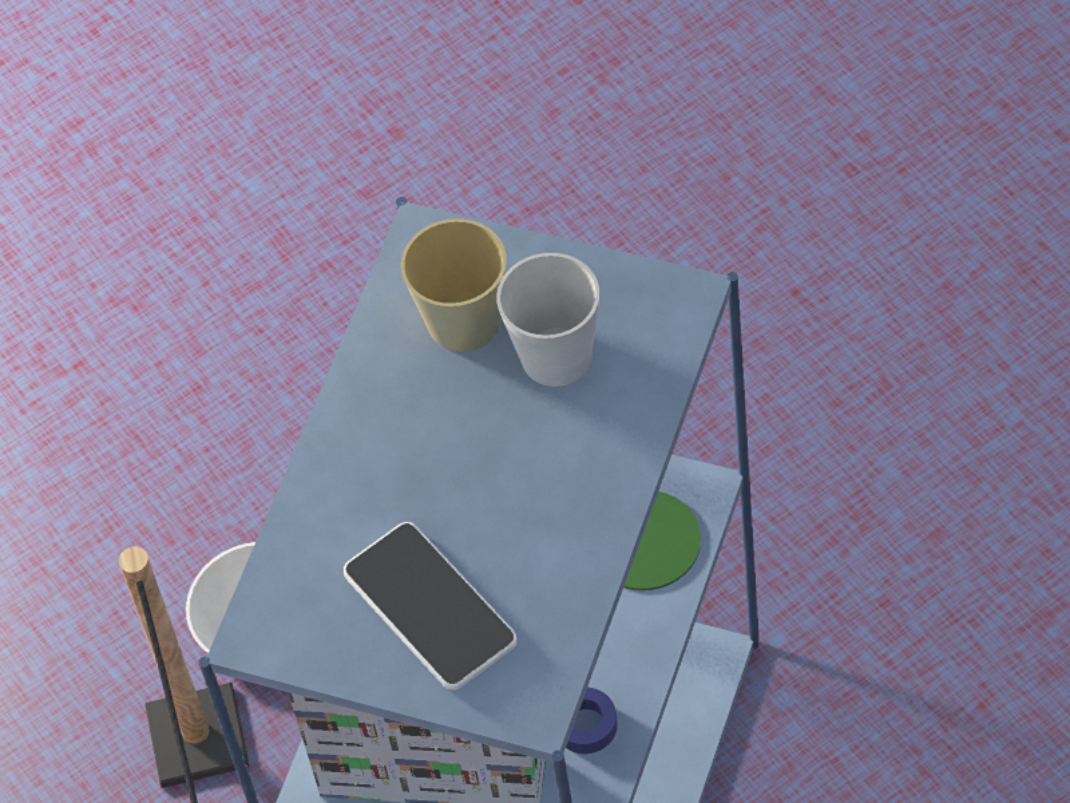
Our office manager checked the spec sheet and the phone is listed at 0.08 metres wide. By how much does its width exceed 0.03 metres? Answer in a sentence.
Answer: That comes to 0.05 metres.
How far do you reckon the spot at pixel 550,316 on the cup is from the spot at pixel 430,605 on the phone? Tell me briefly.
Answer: 0.31 metres
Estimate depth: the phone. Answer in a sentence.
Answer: That's 3.05 metres.
